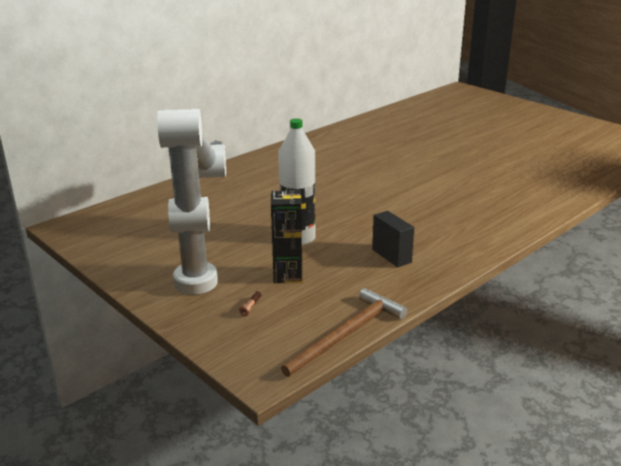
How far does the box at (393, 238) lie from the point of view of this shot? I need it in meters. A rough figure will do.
1.7 meters
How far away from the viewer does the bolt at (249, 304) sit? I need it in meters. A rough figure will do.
1.6 meters
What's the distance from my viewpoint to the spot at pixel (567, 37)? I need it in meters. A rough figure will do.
4.5 meters
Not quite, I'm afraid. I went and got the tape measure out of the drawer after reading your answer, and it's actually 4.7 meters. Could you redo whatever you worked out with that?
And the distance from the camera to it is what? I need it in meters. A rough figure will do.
4.7 meters
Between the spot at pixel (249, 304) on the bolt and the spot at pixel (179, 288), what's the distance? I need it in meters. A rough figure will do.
0.2 meters
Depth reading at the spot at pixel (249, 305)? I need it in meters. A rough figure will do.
1.6 meters
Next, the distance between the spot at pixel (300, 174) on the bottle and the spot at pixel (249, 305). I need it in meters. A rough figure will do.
0.4 meters
